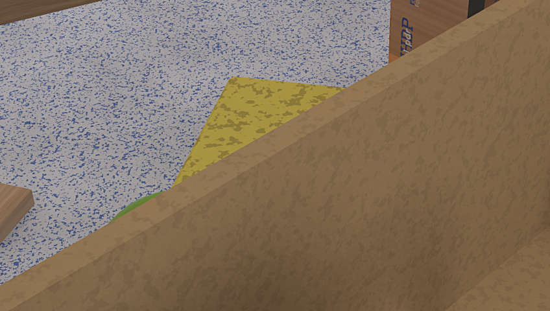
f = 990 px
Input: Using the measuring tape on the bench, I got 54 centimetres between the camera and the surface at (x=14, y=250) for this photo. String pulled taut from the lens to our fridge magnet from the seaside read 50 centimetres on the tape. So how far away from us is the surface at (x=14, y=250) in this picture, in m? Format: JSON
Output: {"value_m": 0.54}
